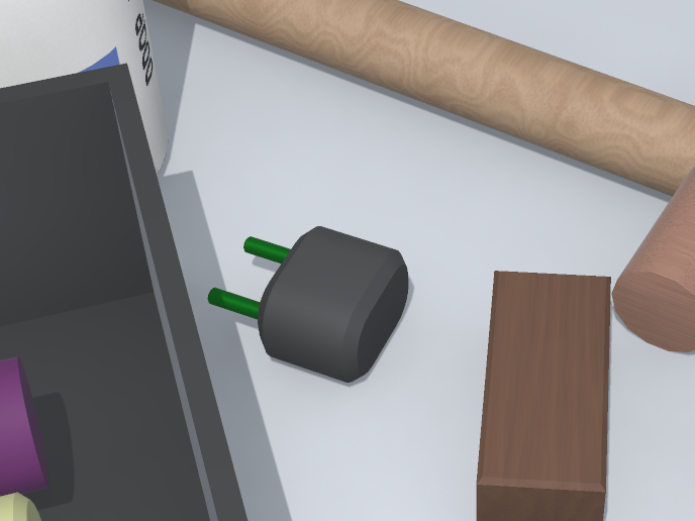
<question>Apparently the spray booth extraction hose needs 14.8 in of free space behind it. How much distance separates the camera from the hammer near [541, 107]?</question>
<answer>around 17.9 in</answer>
